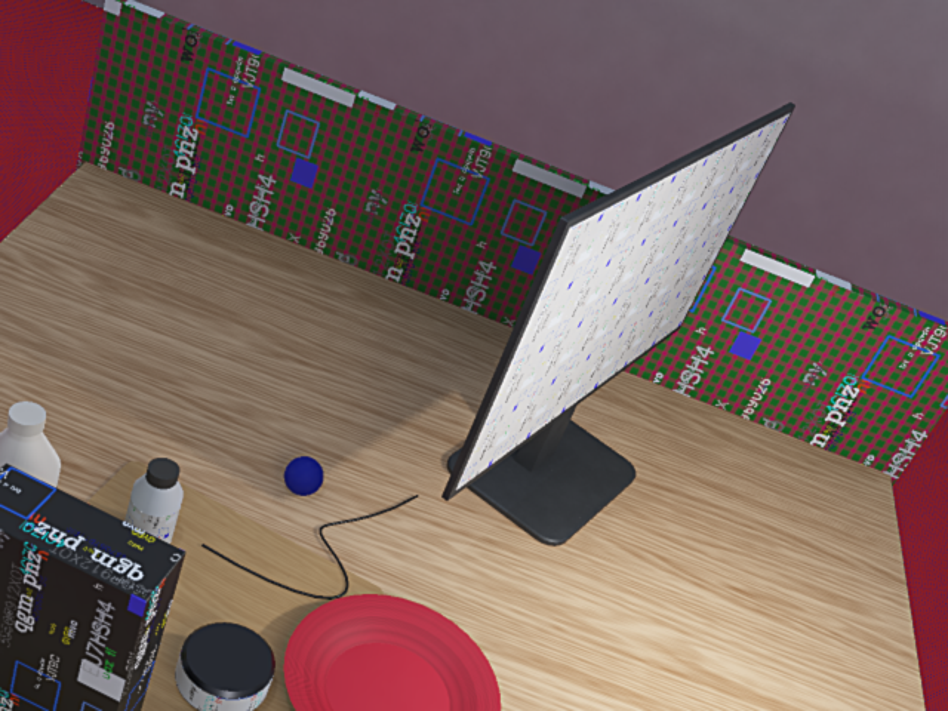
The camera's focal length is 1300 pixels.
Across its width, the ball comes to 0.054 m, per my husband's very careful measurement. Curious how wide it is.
0.054 m.
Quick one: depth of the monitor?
1.845 m.
